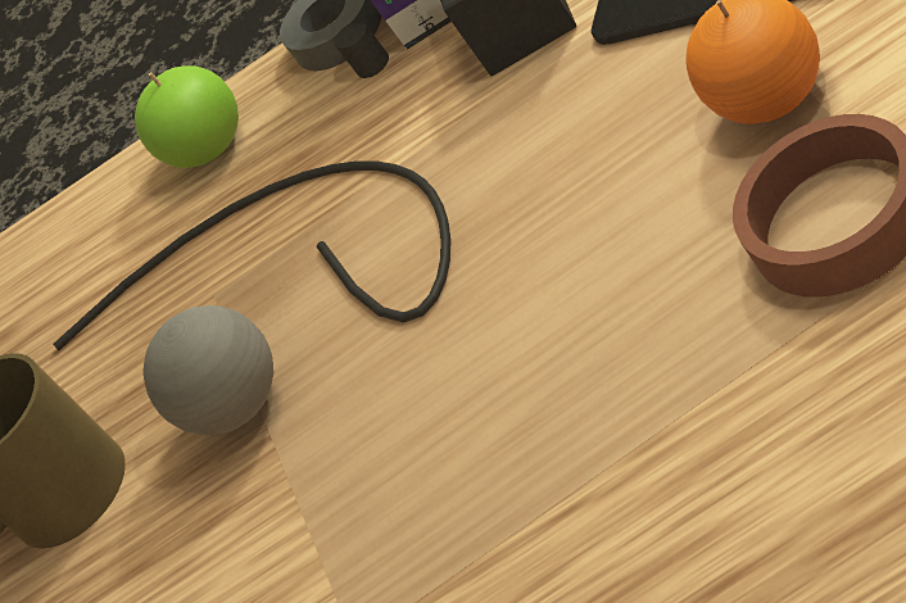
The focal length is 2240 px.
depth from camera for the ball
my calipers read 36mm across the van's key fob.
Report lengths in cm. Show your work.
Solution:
True span ~ 6.5 cm
Opposite edges: (144, 370), (272, 370)
Span in pixels = 272 - 144 = 128 px
Distance = focal length * true span / span in pixels = 2240 * 6.5 / 128 = 113.8 cm
